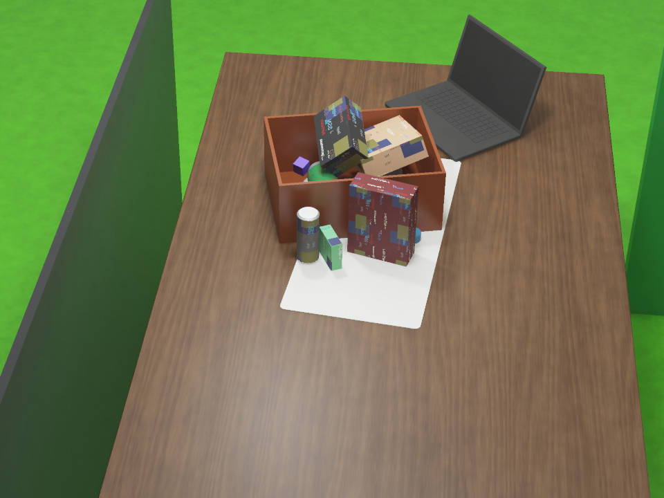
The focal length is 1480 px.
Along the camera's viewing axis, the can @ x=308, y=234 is 3.44 meters out.
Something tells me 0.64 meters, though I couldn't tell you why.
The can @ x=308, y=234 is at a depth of 3.44 meters.
